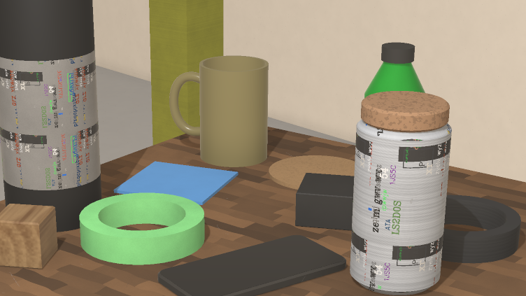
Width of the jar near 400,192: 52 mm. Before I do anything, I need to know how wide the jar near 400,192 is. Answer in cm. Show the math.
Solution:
Actual size = 5.2 cm (your figure)
Answer: 5.2 cm
